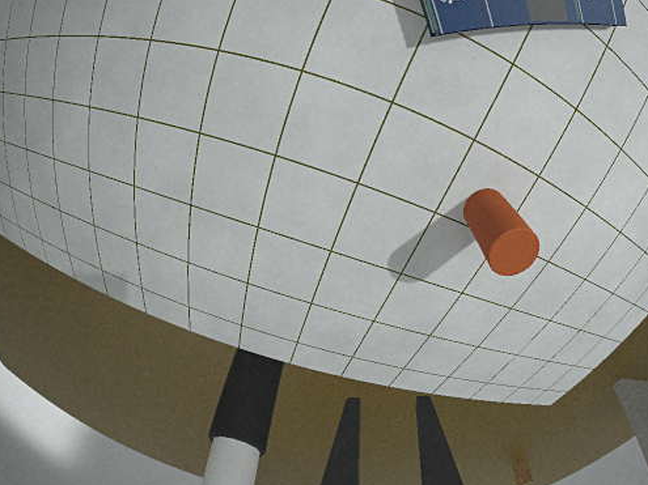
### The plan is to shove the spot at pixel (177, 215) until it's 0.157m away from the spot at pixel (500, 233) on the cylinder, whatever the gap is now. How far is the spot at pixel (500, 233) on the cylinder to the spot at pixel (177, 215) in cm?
19.7 cm

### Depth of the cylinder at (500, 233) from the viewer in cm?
12.5 cm

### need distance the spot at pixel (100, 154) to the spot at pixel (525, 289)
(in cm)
33.1 cm

